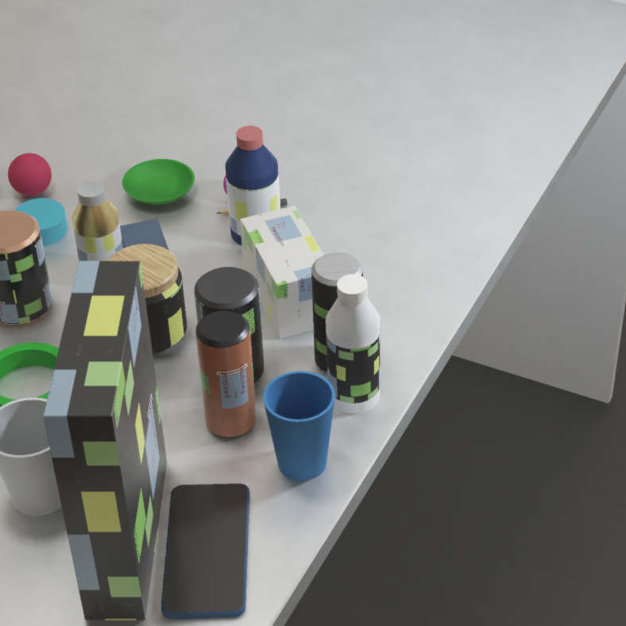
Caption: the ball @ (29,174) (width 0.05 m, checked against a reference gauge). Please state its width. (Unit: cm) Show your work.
Actual size = 5.0 cm (your figure)
No estimate is needed, so the answer is 5.0 cm.
